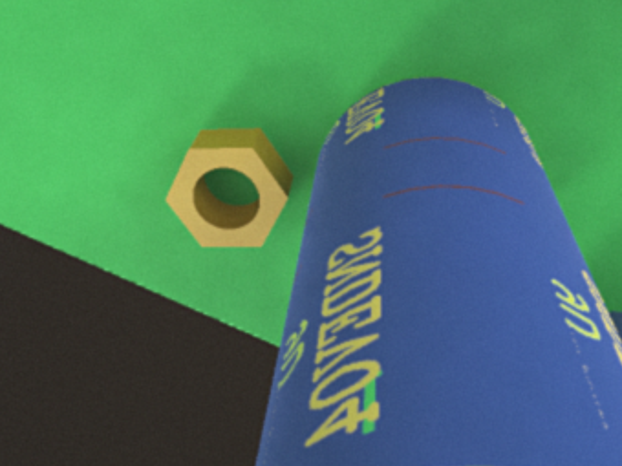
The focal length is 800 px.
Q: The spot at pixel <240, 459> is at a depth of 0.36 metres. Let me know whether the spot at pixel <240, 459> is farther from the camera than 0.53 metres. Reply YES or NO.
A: NO
